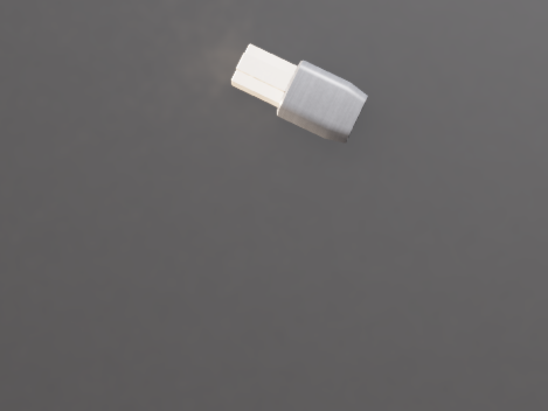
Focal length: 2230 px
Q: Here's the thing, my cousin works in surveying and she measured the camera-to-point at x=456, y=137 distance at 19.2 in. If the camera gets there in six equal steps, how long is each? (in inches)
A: 3.2
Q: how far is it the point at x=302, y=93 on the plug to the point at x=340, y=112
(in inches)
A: 0.4
